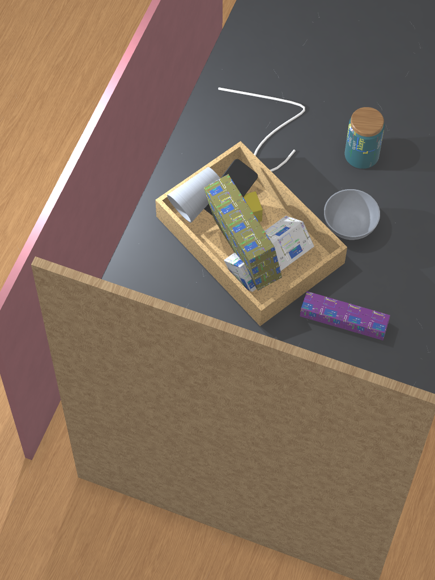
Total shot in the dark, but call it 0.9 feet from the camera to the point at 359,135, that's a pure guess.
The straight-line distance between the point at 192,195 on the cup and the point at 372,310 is 1.6 feet.
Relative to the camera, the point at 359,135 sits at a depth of 11.1 feet.
